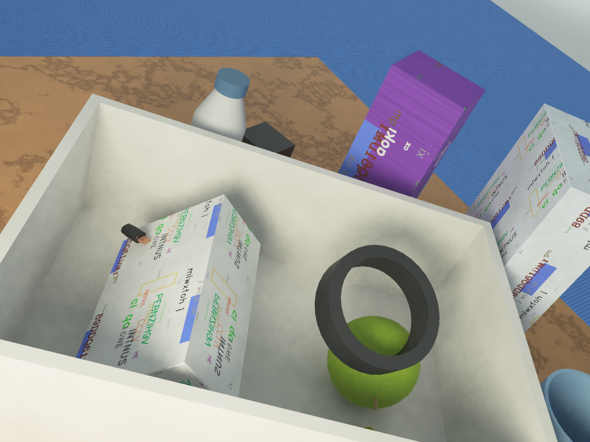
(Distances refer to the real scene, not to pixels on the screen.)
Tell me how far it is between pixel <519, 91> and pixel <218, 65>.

135.7 inches

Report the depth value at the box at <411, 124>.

22.5 inches

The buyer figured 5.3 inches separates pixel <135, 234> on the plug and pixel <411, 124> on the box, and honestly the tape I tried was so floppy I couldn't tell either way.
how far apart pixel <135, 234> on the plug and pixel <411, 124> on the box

11 inches

